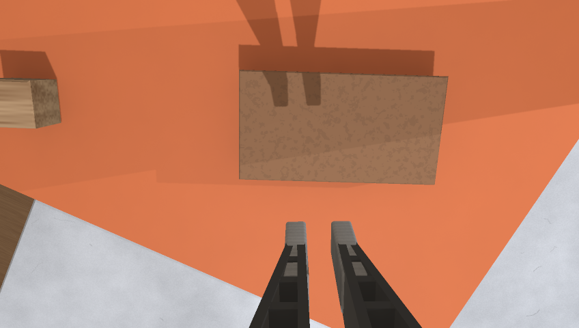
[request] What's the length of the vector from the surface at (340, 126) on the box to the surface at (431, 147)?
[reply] About 5.8 centimetres.
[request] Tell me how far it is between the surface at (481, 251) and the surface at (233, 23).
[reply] About 23.7 centimetres.
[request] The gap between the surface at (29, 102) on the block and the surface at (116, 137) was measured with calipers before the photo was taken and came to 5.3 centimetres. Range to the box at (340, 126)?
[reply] About 23.3 centimetres.
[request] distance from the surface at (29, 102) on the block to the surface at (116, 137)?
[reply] 5.3 centimetres.
